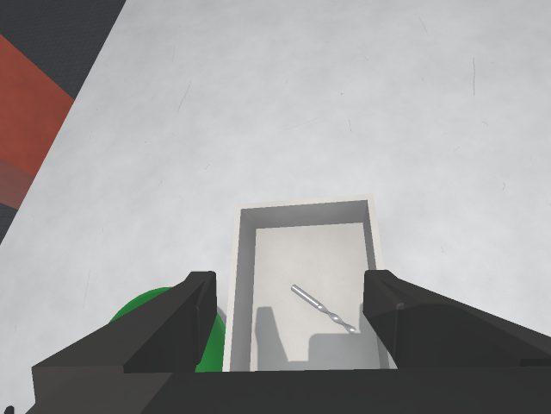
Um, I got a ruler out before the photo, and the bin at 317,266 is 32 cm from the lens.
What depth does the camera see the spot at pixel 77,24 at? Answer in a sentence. It's 242.8 cm away.
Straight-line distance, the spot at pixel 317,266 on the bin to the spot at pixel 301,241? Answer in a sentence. I get 3.5 cm.
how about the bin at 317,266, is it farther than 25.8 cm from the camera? Yes
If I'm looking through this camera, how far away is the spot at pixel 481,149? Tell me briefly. 34.1 cm from the camera.
